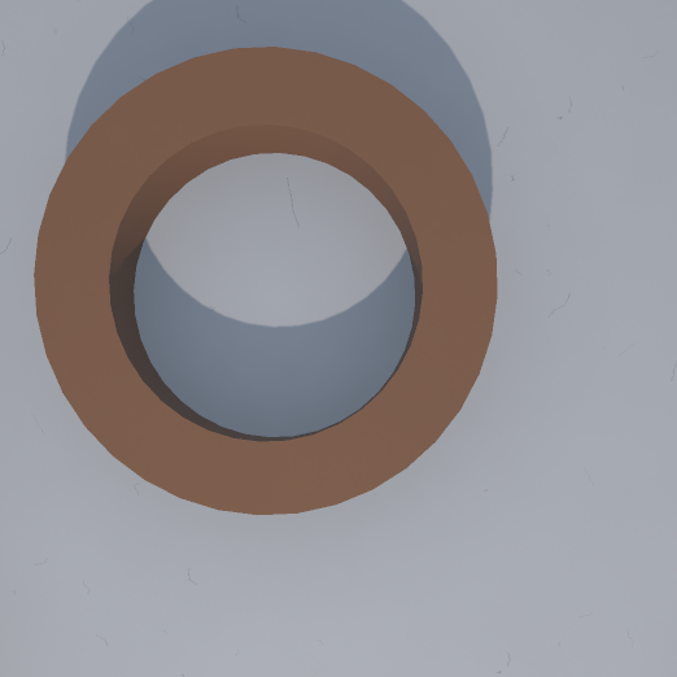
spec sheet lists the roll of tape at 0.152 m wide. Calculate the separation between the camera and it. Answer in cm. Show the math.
Real size ≈ 15.2 cm (your figure)
Edges: (58, 177), (472, 384)
Apparent size = √((472 - 58)² + (384 - 177)²) = 463 px
Focal length ≈ 860 px
Depth = focal length × real size / apparent size = 860 × 15.2 / 463 = 28.2 cm
